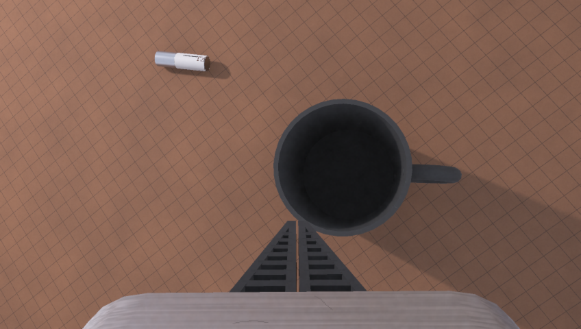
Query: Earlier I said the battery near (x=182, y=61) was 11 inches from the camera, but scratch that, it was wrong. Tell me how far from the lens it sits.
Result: 14 inches
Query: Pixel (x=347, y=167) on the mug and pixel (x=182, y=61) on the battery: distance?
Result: 7 inches
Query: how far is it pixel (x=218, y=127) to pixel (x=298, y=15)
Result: 5 inches
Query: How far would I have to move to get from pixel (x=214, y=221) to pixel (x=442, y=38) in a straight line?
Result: 10 inches
